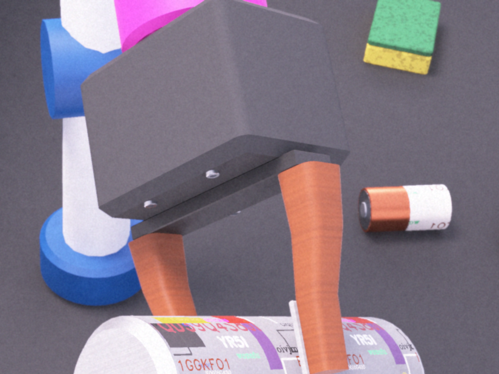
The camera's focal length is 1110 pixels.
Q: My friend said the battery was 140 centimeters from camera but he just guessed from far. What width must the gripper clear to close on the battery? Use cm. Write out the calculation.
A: Depth ~ 81.3 cm
Edge pixels: (403, 186), (405, 230)
Size in pixels = sqrt((405 - 403)**2 + (230 - 186)**2) = 44 px
True size = depth * size in pixels / focal length = 81.3 * 44 / 1110 = 3.2 cm
